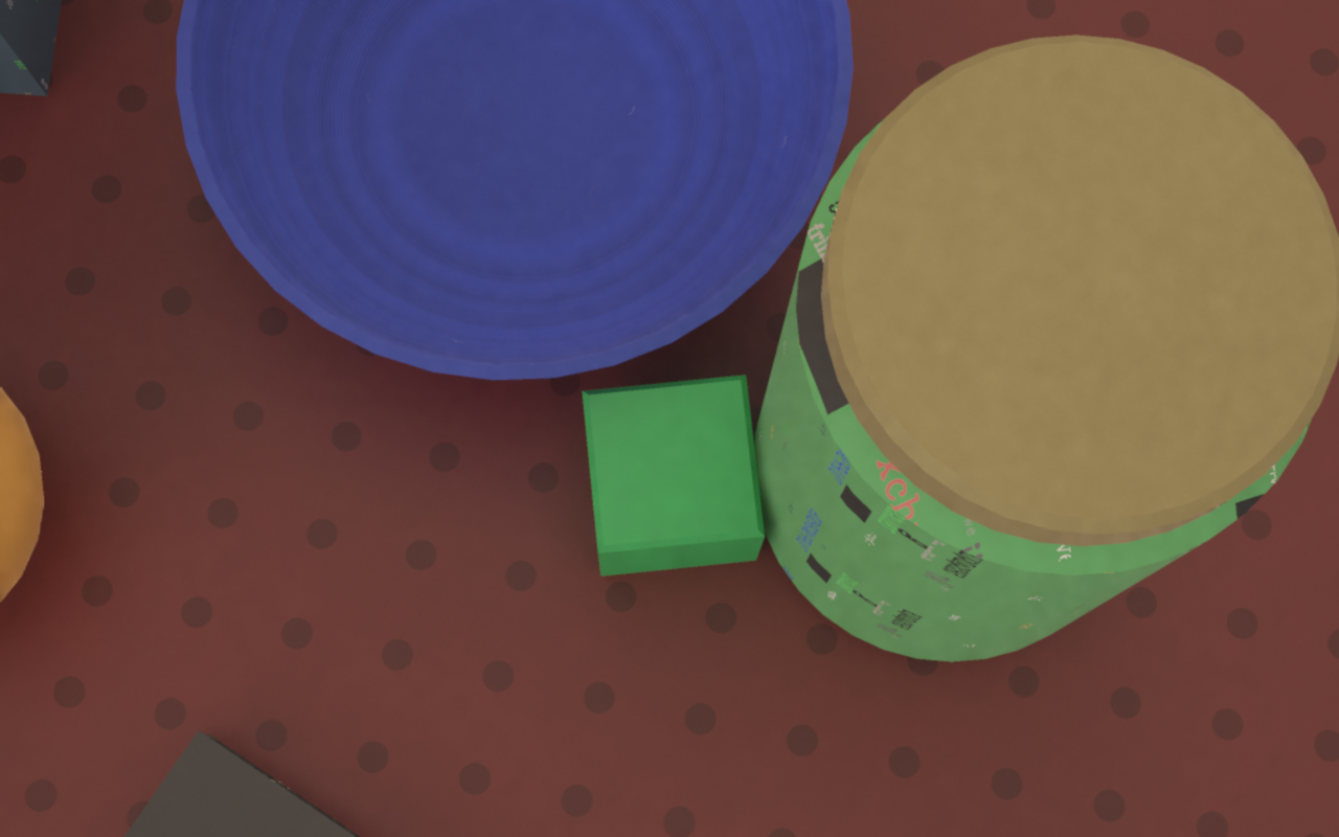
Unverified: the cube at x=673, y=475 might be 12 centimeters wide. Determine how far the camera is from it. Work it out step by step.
True span: about 3.4 cm
Endpoints: (591, 483), (755, 467)
Span in the image = sqrt((755 - 591)^2 + (483 - 467)^2) = 165 px
Focal length: about 2030 px
Depth = focal length * true span / span in the image = 2030 * 3.4 / 165 = 41.8 cm
